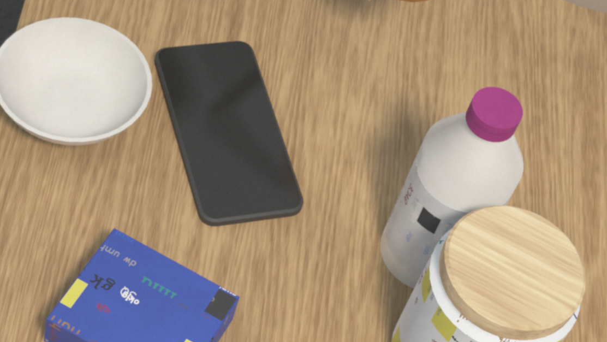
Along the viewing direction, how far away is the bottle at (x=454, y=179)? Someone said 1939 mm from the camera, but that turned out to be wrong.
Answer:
830 mm
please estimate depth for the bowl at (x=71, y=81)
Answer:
954 mm
